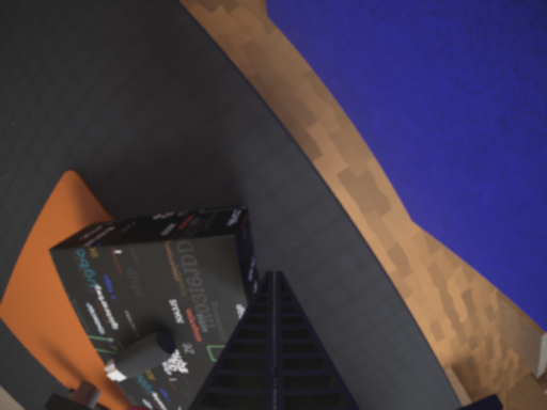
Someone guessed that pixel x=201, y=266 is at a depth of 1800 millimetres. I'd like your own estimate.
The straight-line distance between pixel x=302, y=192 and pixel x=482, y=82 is 282 millimetres.
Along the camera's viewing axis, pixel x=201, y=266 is 104 millimetres out.
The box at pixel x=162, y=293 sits 108 millimetres from the camera.
